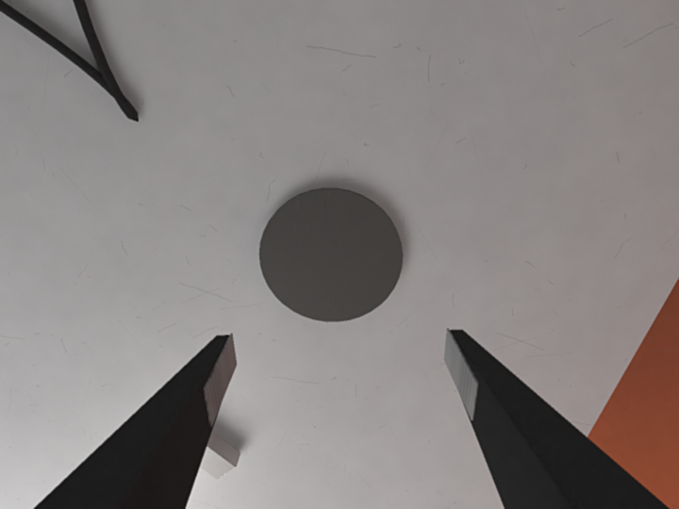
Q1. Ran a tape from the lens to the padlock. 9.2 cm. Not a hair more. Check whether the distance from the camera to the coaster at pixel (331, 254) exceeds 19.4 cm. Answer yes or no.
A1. yes

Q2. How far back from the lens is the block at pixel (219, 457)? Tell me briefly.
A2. The depth is 31.2 cm.

